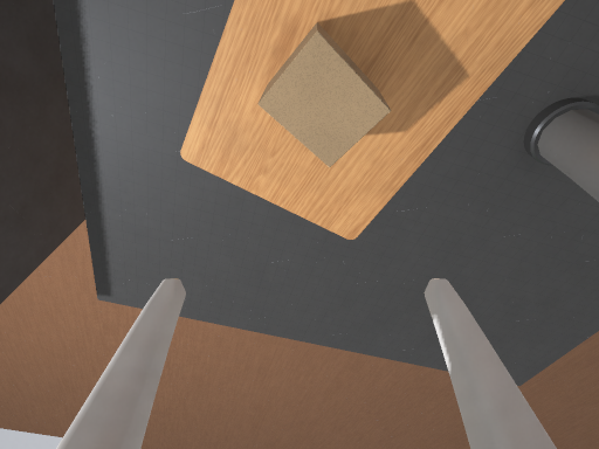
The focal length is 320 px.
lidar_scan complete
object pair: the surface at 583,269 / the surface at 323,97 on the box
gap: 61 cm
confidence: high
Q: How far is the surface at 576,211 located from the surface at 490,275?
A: It comes to 17.5 cm.
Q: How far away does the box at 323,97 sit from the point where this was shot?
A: The depth is 34.8 cm.
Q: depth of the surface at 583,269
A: That's 60.3 cm.
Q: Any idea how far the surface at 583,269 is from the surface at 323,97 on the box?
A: 61 cm
